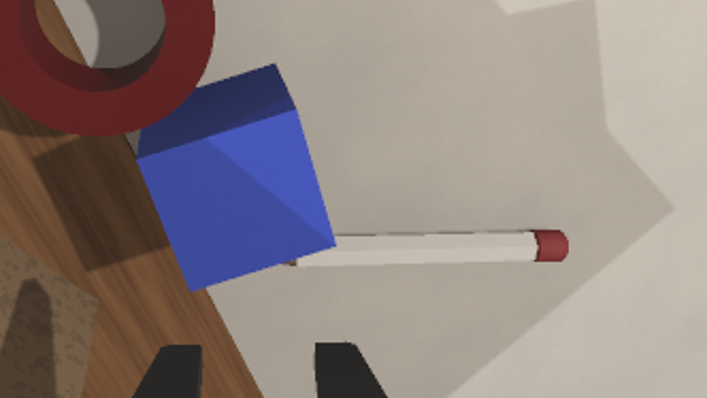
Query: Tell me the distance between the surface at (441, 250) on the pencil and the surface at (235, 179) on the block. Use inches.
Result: 3.1 inches
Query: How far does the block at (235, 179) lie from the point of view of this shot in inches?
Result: 6 inches
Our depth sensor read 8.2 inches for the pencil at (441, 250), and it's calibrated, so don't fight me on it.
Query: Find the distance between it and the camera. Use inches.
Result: 8.2 inches
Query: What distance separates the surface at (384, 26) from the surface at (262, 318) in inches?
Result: 3.8 inches
